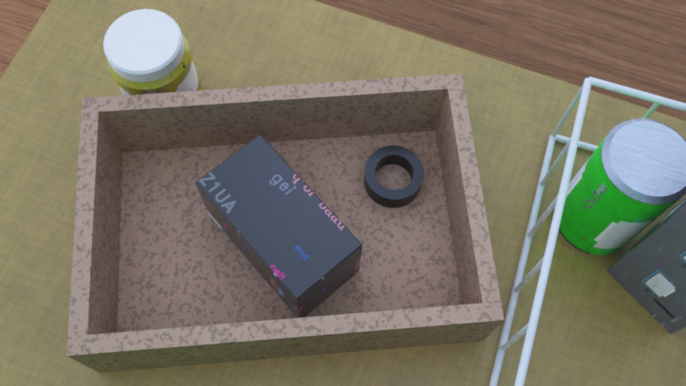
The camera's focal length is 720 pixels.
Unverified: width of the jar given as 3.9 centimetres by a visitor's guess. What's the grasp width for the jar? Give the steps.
Depth ≈ 56.5 cm
Endpoints: (109, 68), (187, 44)
Apparent size = √((187 − 109)² + (68 − 44)²) = 82 px
Actual size = depth × apparent size ÷ focal length = 56.5 × 82 ÷ 720 = 6.4 cm
